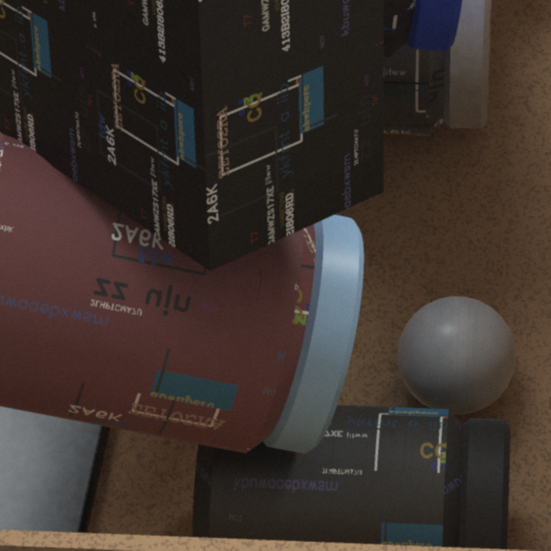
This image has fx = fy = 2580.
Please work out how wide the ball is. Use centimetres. 3.9
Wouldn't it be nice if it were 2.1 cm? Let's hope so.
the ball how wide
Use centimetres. 3.9
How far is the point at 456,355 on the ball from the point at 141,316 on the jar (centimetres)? 14.5
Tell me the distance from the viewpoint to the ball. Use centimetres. 85.1
